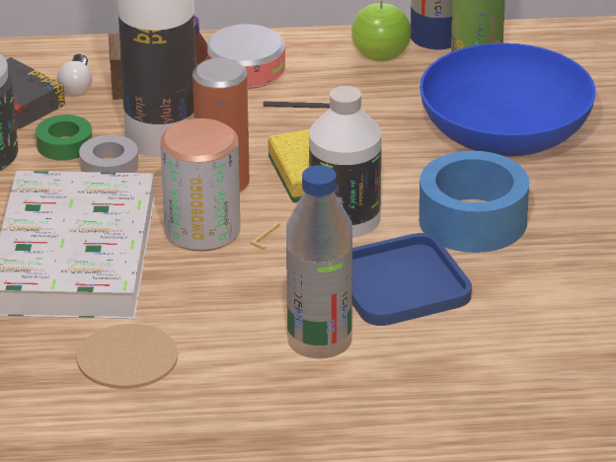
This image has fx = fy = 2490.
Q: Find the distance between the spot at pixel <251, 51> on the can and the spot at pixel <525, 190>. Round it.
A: Approximately 0.4 metres
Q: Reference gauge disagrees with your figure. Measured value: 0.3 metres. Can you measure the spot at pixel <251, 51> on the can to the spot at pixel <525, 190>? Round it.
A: 0.3 metres
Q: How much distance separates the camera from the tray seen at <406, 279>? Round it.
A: Approximately 1.8 metres
